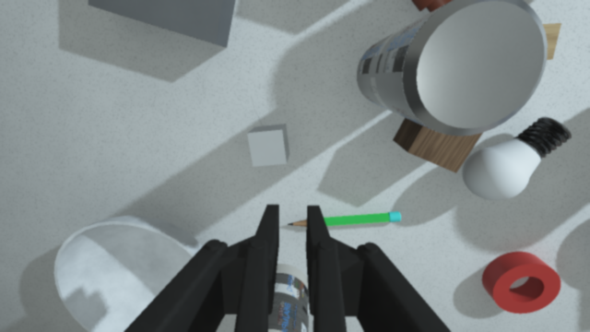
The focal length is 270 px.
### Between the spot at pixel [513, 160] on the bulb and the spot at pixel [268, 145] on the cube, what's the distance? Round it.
about 0.19 m

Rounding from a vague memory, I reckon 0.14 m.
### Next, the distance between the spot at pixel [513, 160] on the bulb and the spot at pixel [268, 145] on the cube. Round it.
about 0.19 m

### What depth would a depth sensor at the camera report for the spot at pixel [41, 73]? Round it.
about 0.25 m

